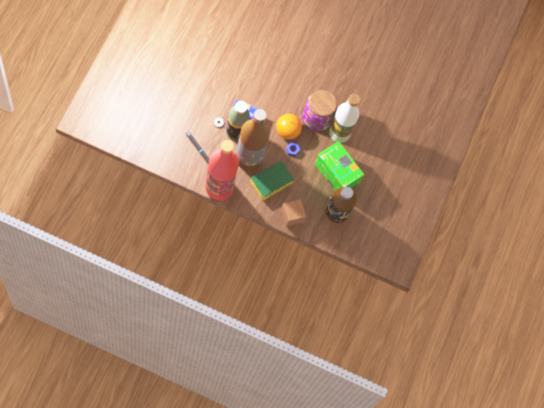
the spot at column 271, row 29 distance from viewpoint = 10.9 ft
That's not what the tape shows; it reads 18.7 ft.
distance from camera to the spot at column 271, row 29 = 18.7 ft
